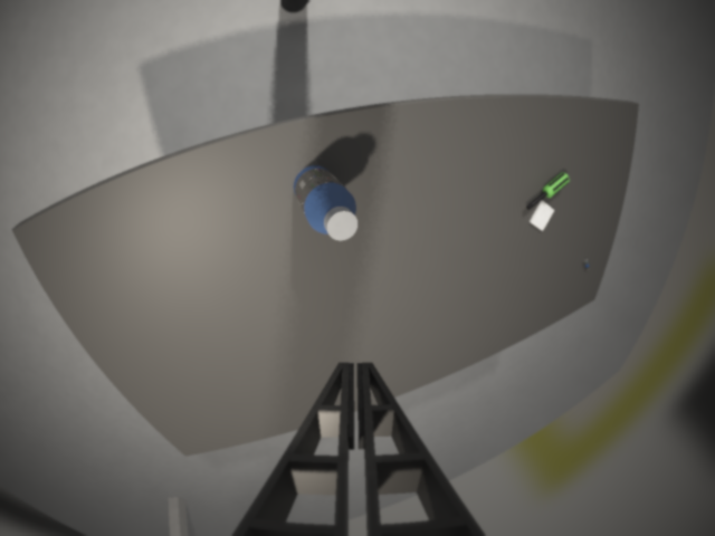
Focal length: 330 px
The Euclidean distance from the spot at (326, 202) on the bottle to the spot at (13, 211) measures 1423 millimetres.
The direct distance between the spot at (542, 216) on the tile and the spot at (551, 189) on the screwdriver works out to 66 millimetres.
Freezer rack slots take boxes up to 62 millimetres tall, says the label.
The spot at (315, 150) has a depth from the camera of 391 millimetres.
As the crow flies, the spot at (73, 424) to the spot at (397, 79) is 2608 millimetres.
